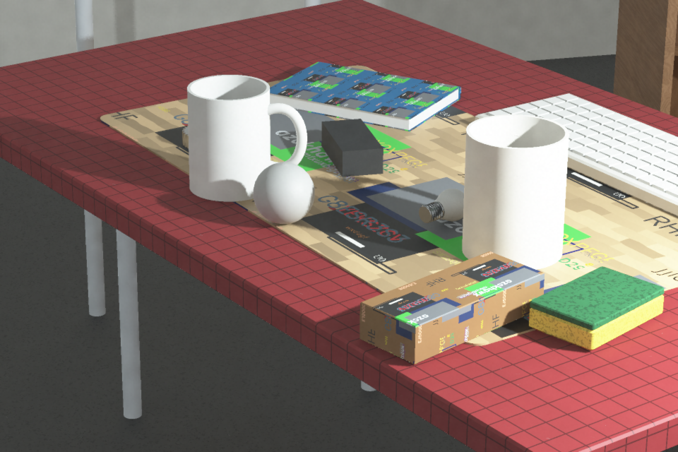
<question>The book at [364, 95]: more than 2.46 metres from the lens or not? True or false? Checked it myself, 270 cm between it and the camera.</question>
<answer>true</answer>
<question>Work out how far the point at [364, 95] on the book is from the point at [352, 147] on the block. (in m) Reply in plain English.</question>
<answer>Measured in 3D, the distance from the point at [364, 95] on the book to the point at [352, 147] on the block is 0.26 metres.</answer>
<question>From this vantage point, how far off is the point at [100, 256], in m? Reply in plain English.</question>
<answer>The z-distance from the camera to the point at [100, 256] is 4.25 metres.</answer>
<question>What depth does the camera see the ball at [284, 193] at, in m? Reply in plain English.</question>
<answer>The distance between the lens and the ball at [284, 193] is 2.27 metres.</answer>
